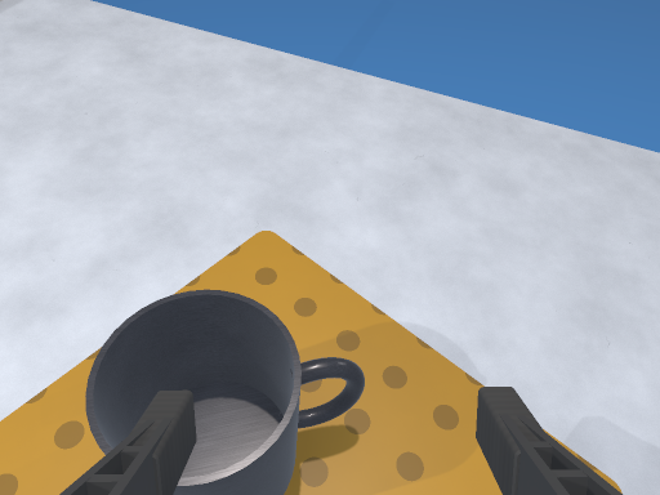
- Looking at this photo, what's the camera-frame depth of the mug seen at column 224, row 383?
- 31.9 cm.
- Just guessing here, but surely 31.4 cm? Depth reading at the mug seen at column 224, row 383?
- 31.9 cm.
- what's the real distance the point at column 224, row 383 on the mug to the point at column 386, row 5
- 239.6 cm.
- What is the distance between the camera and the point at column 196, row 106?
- 51.1 cm.
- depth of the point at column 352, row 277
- 38.6 cm.
